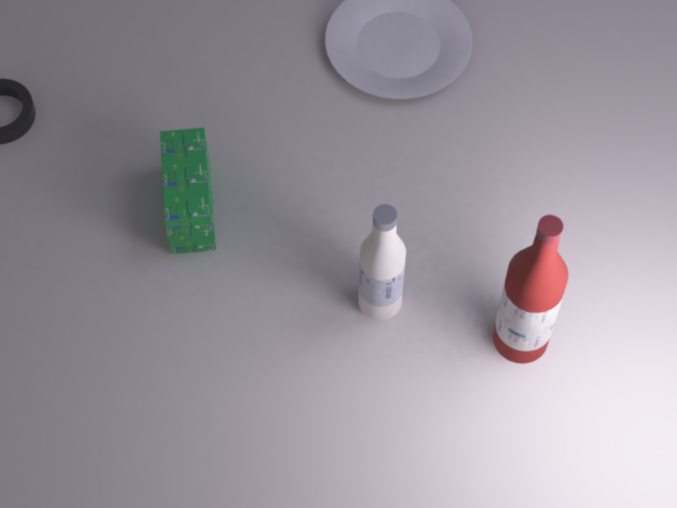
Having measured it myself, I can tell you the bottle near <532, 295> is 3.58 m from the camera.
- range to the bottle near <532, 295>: 3.58 m
